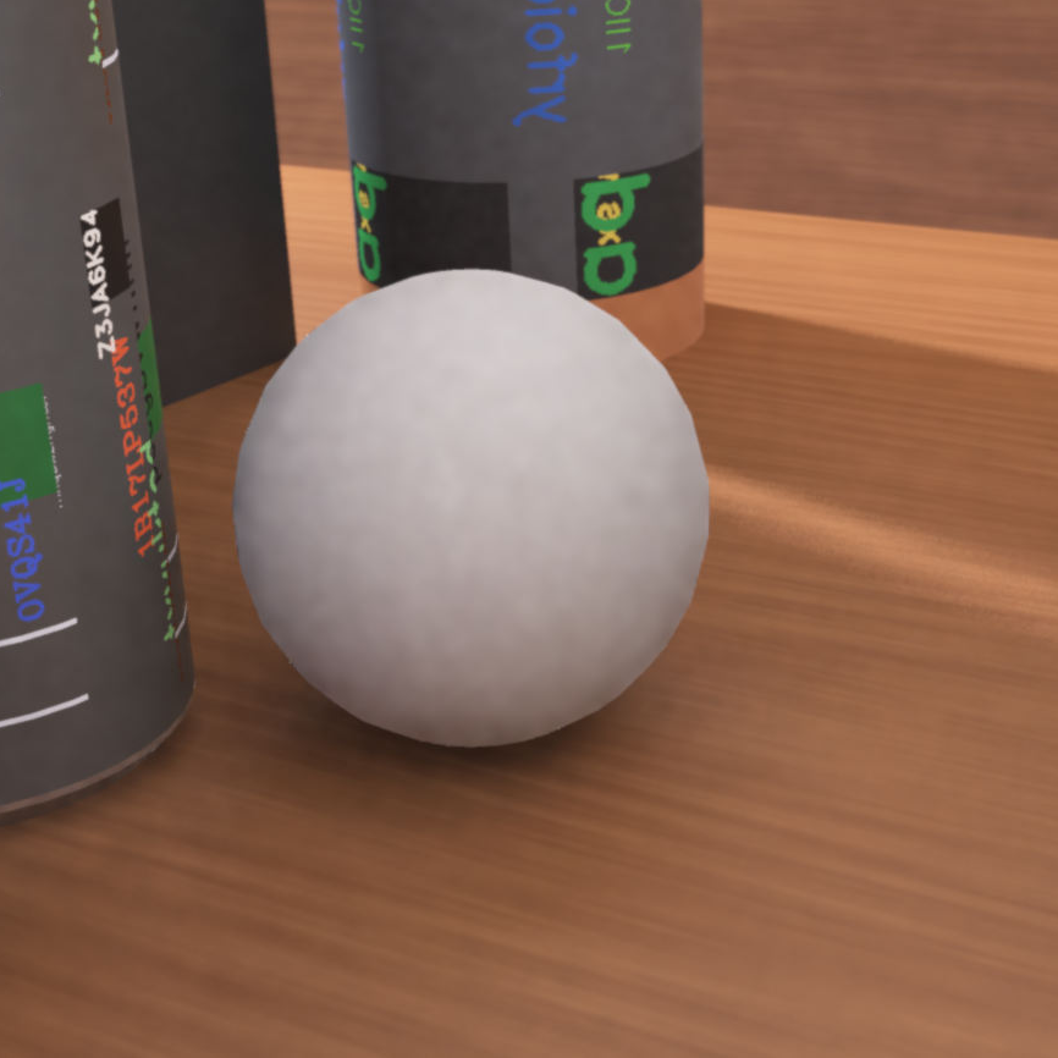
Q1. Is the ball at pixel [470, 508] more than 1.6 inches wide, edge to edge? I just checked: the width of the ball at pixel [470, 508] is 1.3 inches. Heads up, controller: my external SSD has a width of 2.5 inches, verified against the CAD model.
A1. no

